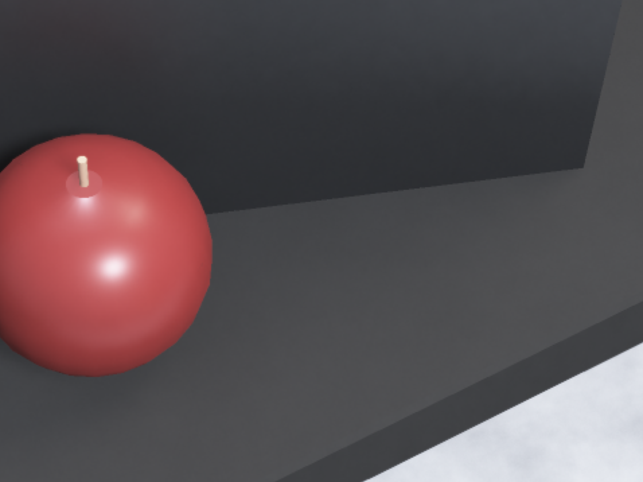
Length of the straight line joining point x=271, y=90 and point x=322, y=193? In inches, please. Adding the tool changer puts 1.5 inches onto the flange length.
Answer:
About 2.1 inches
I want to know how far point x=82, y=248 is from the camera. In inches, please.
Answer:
About 20.7 inches
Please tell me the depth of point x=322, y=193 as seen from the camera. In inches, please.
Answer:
About 24.1 inches
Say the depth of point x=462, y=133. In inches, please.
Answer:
About 23.7 inches
